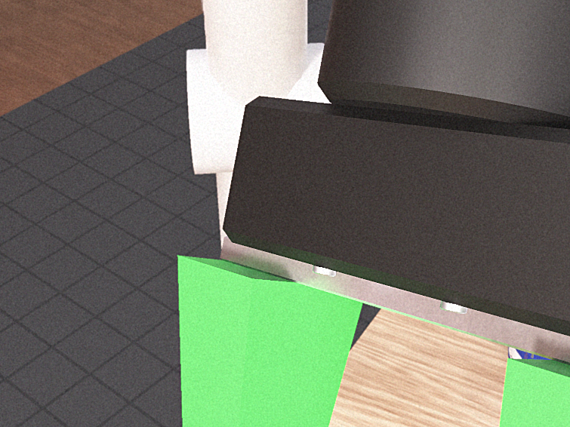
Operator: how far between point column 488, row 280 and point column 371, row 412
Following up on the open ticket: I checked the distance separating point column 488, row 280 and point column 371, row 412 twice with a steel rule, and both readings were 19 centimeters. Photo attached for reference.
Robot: 19 centimeters.
